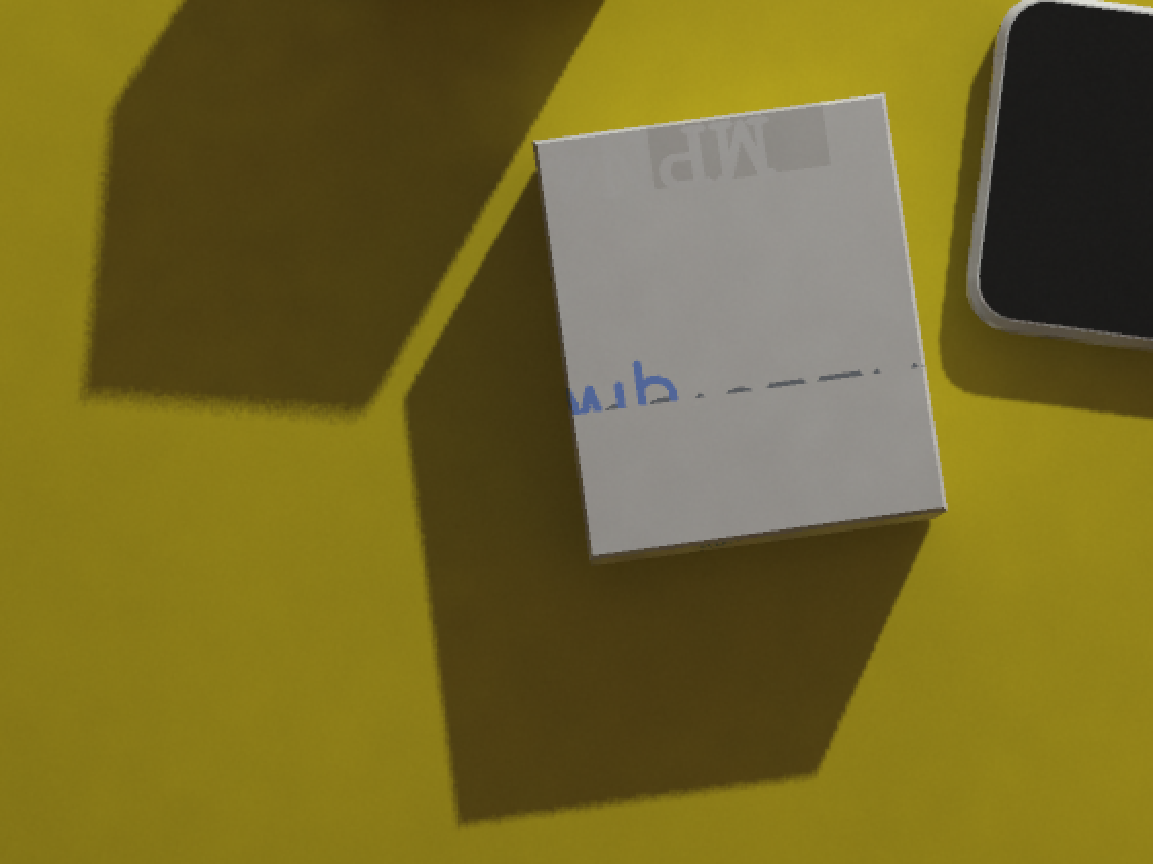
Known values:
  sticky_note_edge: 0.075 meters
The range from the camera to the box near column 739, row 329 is 0.586 meters.
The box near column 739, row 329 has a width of 0.071 meters.
